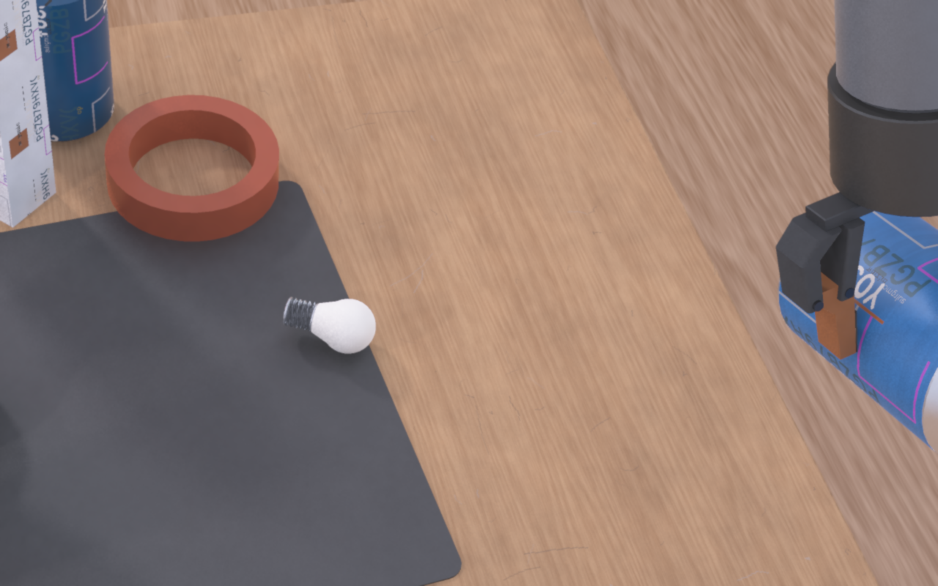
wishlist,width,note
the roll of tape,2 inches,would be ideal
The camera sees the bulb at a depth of 39 inches.
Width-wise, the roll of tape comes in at 4 inches.
